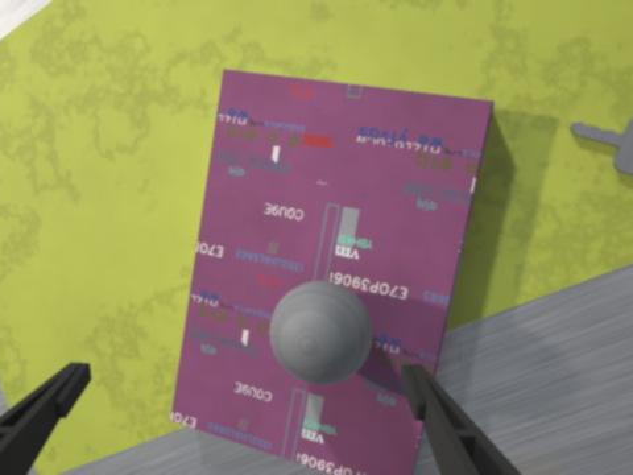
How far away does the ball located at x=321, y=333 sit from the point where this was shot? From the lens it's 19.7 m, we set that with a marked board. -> It looks closer to 19.7 cm, so I'd double-check that 19.7 m.
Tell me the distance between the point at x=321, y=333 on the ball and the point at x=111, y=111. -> Approximately 17.4 cm
